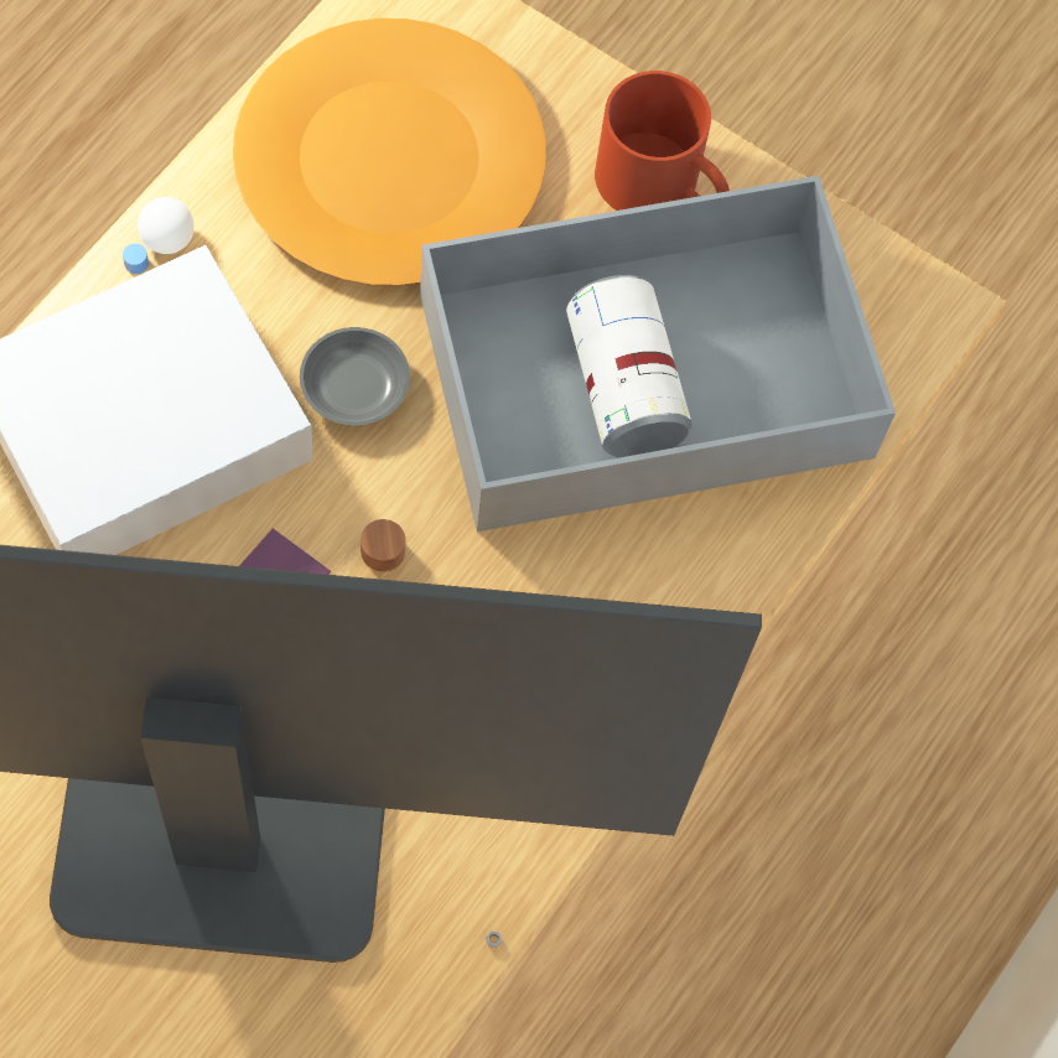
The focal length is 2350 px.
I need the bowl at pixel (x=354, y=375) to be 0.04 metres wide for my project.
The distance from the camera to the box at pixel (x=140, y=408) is 1.68 metres.
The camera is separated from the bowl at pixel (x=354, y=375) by 1.76 metres.
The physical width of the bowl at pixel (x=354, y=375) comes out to 0.08 metres.
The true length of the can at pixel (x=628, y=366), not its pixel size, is 0.13 metres.
